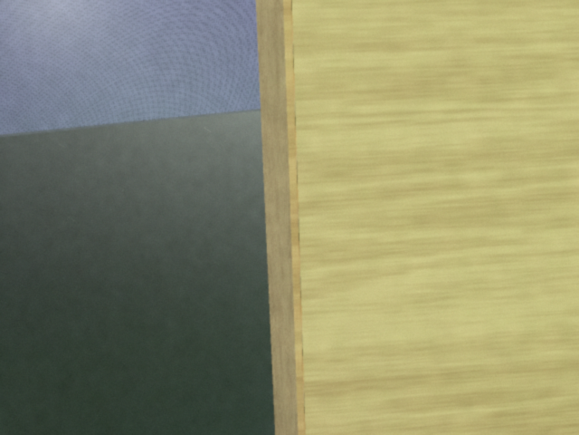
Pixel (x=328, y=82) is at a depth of 35.9 centimeters.
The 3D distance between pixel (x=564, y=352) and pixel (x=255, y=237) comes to 71.7 centimeters.
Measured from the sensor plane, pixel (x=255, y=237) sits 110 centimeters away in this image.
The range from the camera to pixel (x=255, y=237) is 110 centimeters.
